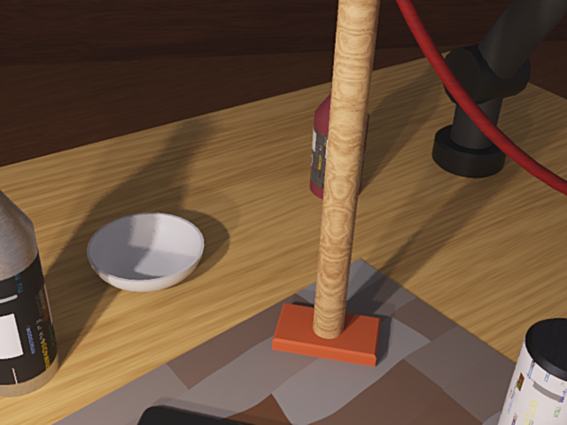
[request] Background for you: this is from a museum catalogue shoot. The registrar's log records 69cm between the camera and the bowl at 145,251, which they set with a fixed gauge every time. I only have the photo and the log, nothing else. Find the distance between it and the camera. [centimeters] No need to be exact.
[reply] 69cm
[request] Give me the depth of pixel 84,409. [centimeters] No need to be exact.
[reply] 53cm
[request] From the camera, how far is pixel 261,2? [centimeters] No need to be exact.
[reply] 247cm
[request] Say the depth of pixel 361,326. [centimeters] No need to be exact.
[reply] 60cm
